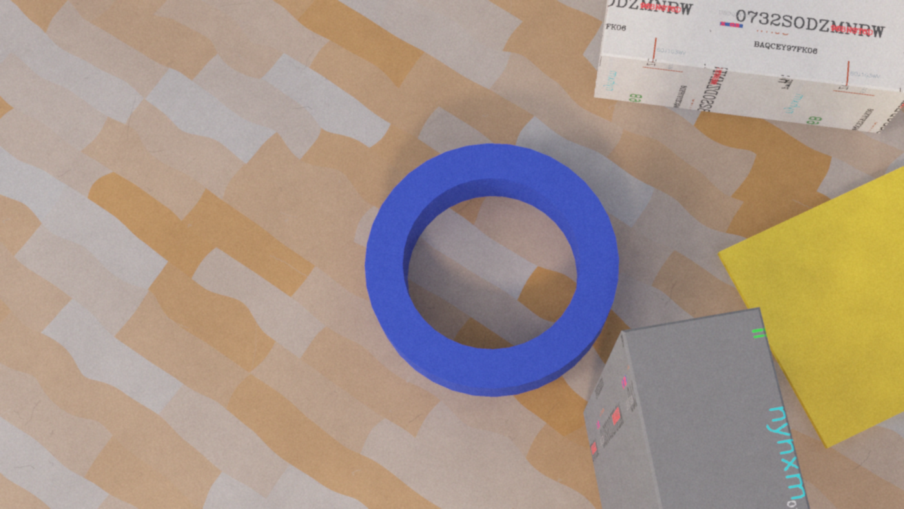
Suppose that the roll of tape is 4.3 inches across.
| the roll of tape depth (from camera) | 19 inches |
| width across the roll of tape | 4.3 inches |
